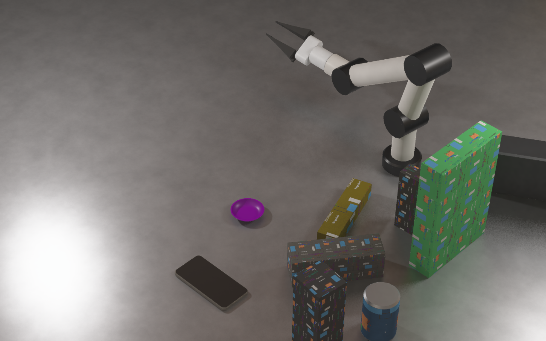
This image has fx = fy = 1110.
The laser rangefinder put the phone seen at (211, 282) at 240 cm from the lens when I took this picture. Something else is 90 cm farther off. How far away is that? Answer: 330 cm.
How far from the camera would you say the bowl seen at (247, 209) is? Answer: About 258 cm.
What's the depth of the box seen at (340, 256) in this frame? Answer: About 237 cm.
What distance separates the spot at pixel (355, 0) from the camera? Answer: About 329 cm.
